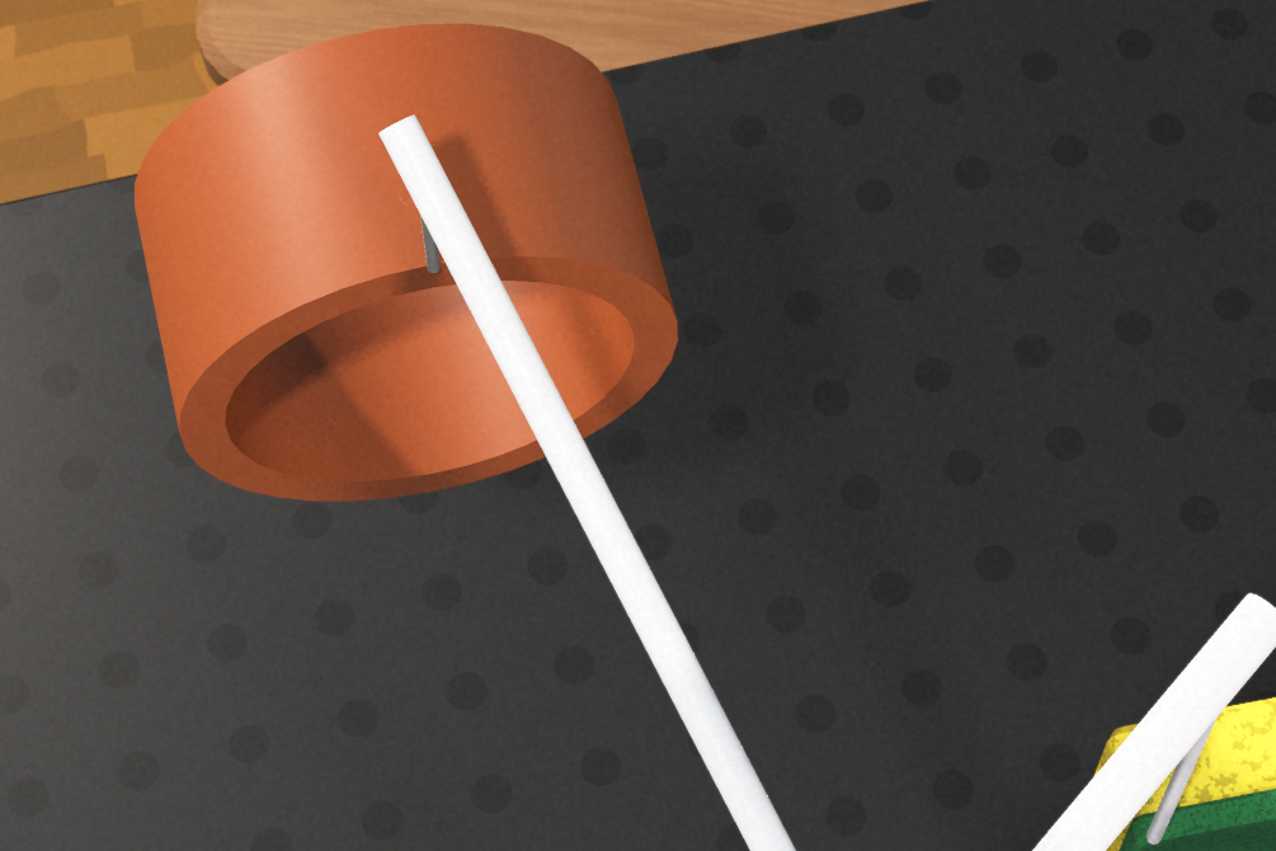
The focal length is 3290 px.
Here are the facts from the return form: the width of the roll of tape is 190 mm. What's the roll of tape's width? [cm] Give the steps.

Actual size ≈ 19.0 cm (given)
Answer: 19.0 cm
